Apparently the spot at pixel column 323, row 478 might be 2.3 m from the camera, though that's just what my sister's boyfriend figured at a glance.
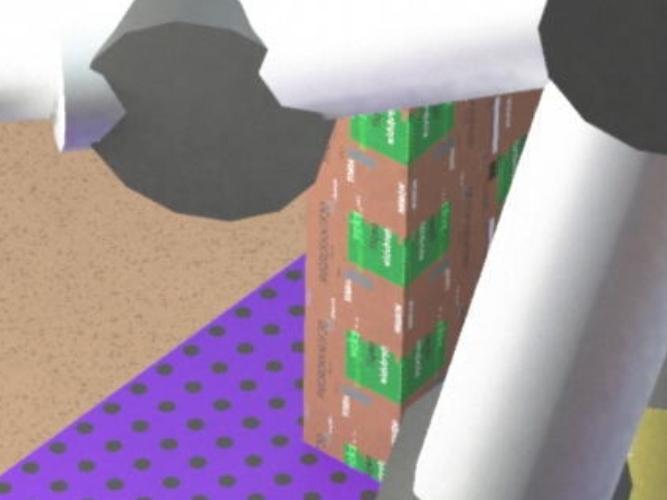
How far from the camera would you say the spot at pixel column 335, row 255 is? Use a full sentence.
The distance from the camera to the spot at pixel column 335, row 255 is 2.25 m.
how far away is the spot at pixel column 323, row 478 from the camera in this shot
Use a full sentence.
The camera sees the spot at pixel column 323, row 478 at a depth of 2.31 m.
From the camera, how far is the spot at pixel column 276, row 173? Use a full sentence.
The spot at pixel column 276, row 173 has a depth from the camera of 1.95 m.
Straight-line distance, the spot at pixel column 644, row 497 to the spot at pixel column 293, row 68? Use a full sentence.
Taking depth into account, the spot at pixel column 644, row 497 and the spot at pixel column 293, row 68 are 0.33 m apart.
